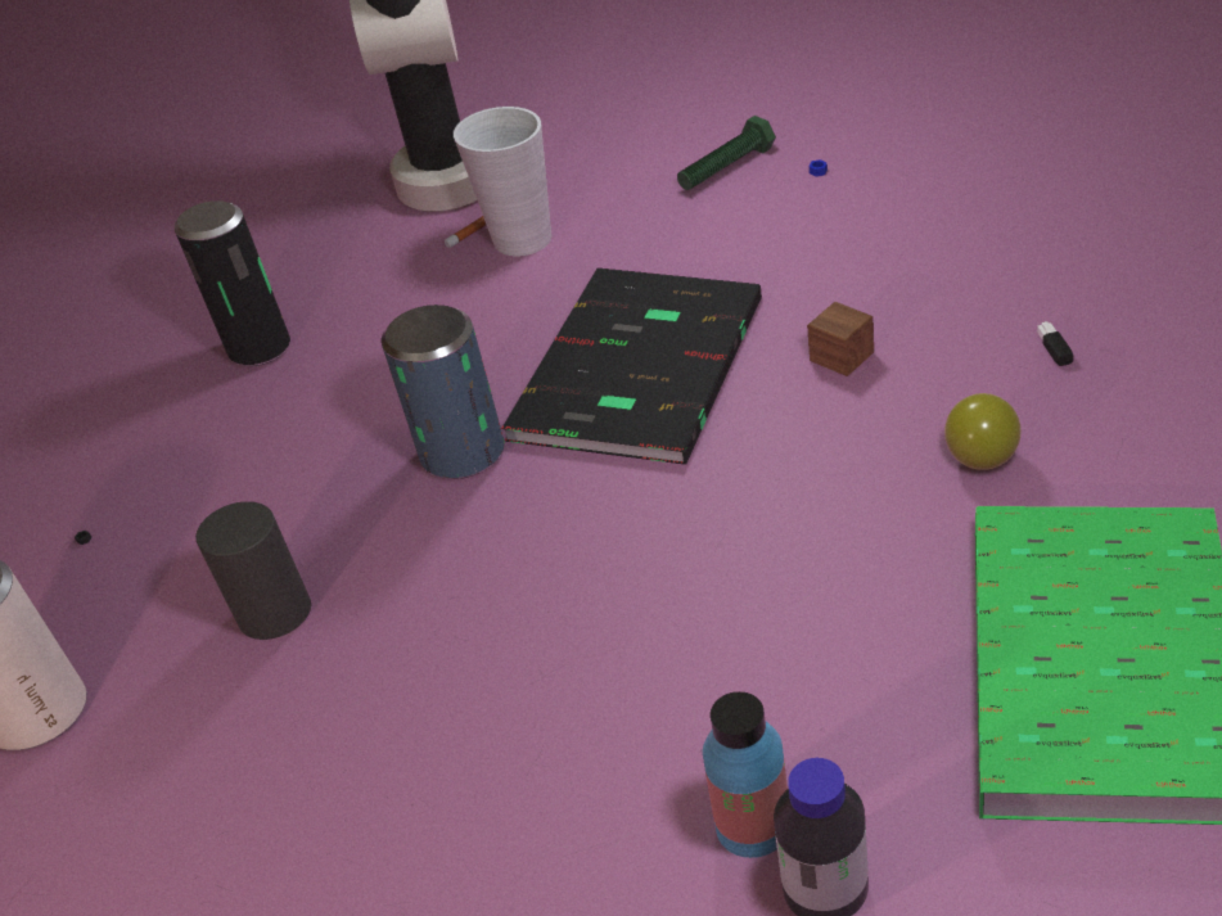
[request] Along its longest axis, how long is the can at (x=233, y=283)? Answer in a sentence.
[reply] The longest visible dimension of the can at (x=233, y=283) is 14 centimetres.
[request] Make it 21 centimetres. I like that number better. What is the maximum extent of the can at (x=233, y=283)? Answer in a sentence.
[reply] The overall length of the can at (x=233, y=283) works out to 14 centimetres.
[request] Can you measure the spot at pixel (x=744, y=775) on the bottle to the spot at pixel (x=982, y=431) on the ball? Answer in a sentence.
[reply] The distance from the spot at pixel (x=744, y=775) on the bottle to the spot at pixel (x=982, y=431) on the ball is 36 centimetres.
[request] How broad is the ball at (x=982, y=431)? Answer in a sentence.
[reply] For the ball at (x=982, y=431), the width is 6 centimetres.
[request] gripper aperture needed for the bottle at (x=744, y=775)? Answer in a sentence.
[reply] The true width of the bottle at (x=744, y=775) is 4 centimetres.
